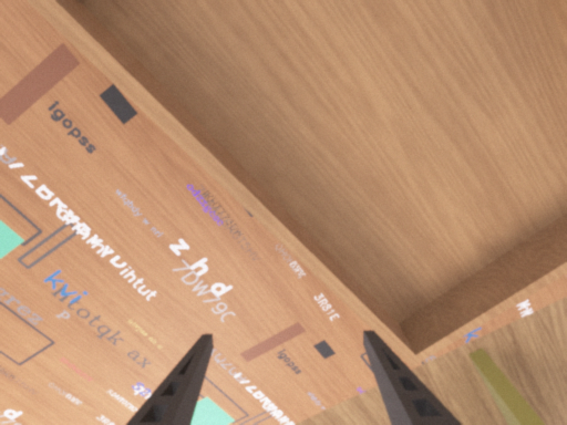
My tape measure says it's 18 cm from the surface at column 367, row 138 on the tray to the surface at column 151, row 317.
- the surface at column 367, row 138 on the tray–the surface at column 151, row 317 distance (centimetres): 18
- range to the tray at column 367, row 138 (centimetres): 15.8
